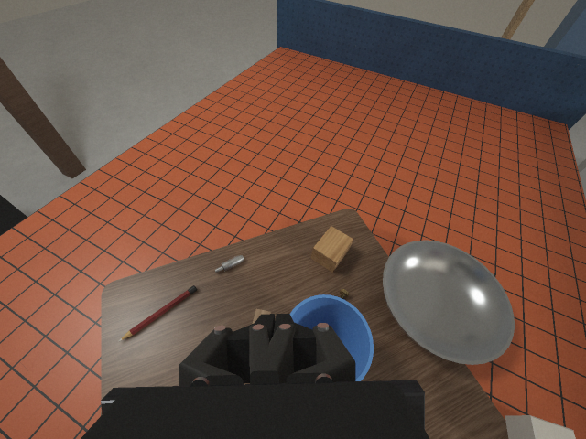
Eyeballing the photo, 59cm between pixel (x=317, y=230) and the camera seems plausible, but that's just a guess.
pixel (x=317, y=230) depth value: 39cm
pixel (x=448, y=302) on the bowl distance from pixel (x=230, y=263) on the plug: 28cm
